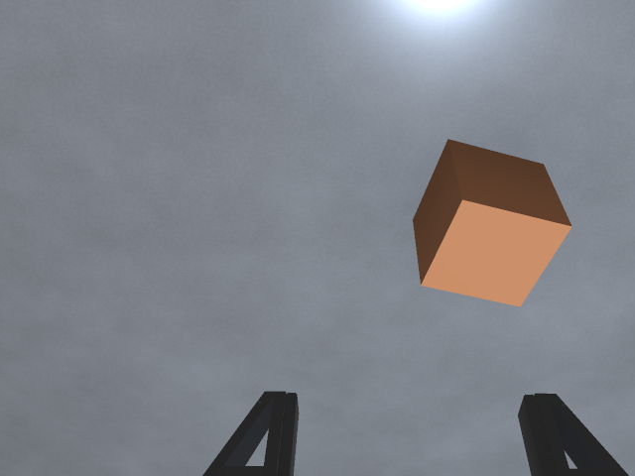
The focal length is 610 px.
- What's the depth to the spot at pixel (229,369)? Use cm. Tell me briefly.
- Looks like 26.8 cm.
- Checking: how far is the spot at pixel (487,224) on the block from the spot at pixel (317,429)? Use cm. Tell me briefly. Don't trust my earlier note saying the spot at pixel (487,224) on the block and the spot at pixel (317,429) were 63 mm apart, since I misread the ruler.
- 16.5 cm
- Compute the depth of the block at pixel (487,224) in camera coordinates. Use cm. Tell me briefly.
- Around 17 cm.
